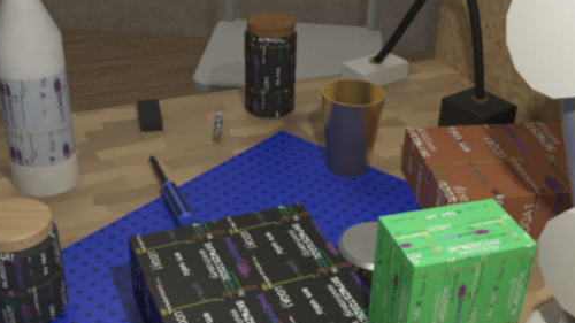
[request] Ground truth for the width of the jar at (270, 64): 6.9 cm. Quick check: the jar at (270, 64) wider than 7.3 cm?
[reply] no
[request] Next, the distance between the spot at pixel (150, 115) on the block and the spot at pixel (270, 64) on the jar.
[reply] 18.2 cm
